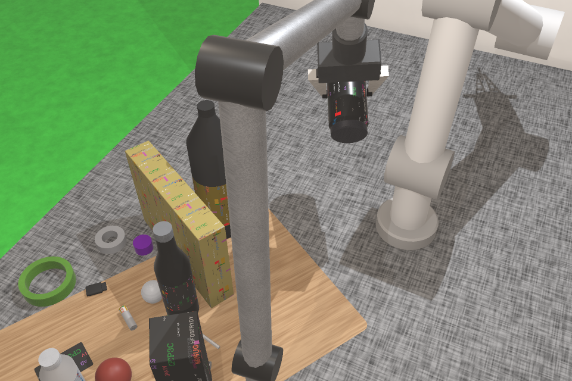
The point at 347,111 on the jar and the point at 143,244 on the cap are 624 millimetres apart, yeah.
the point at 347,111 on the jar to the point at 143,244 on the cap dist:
624 millimetres
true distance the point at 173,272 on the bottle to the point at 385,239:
567 millimetres
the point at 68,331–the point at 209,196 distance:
446 millimetres
